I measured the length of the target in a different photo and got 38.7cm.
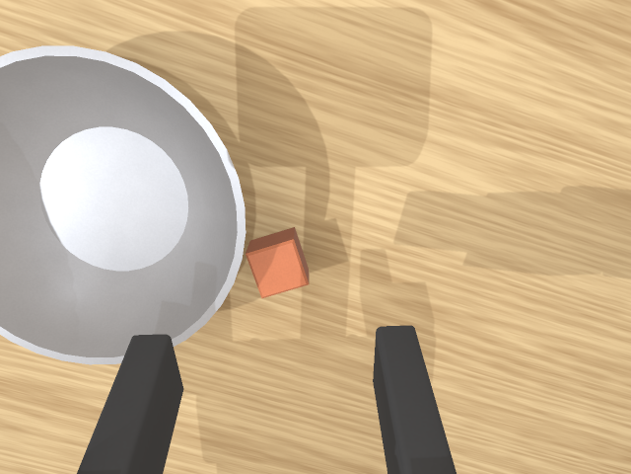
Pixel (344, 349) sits 22.5cm from the camera.
